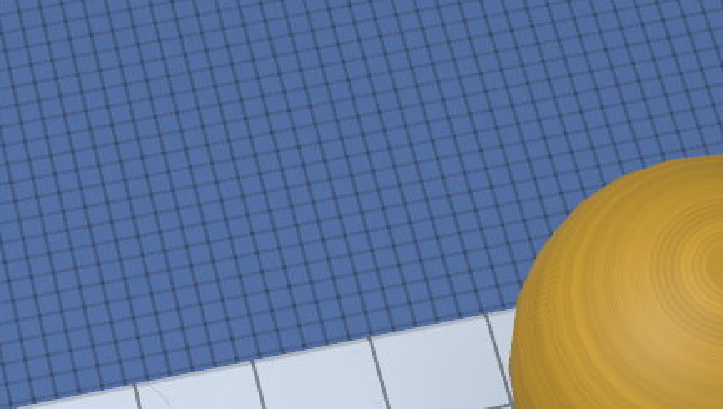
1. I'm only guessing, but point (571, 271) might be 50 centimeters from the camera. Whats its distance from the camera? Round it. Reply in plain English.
The camera sees point (571, 271) at a depth of 65 centimeters.
